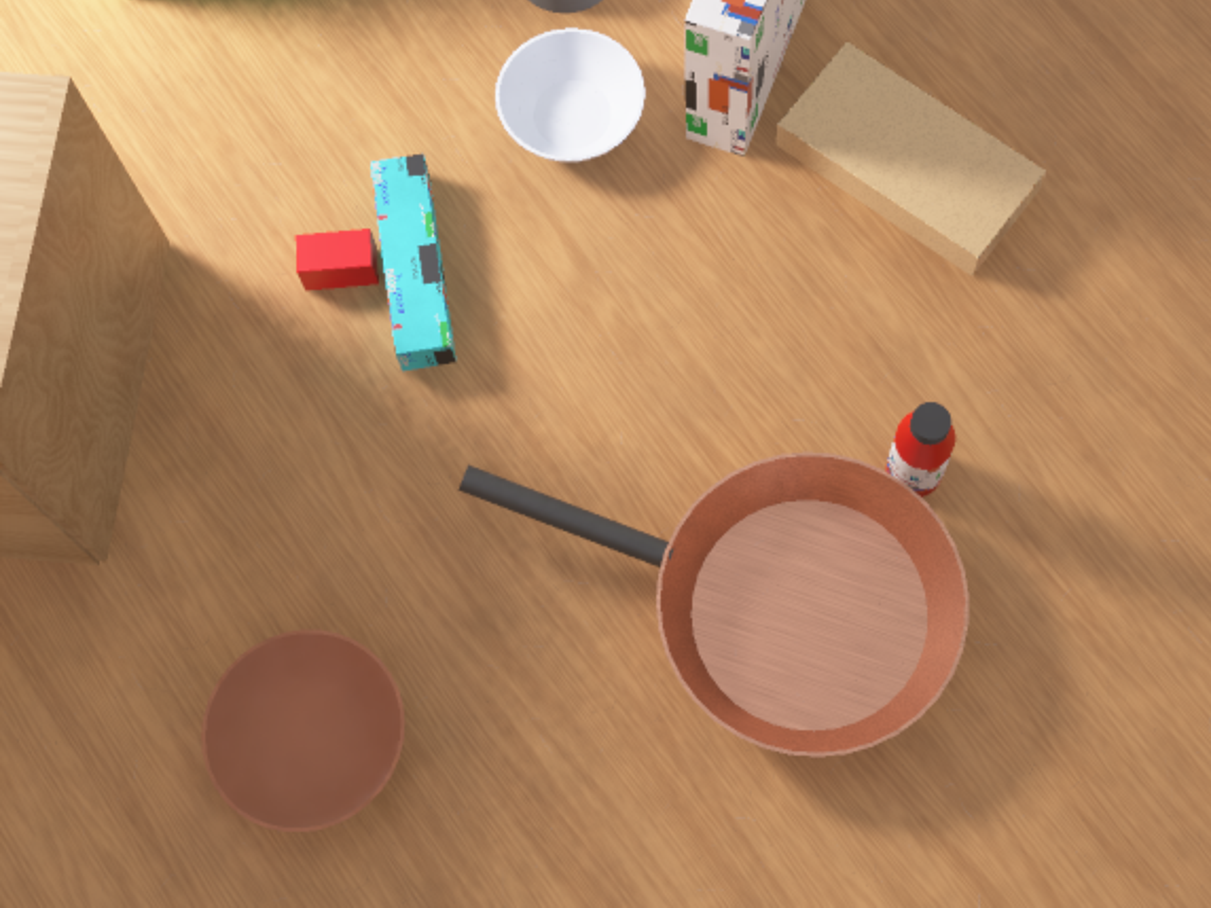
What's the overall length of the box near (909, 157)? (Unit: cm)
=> 21 cm
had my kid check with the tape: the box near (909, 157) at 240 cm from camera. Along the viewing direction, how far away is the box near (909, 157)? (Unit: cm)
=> 240 cm
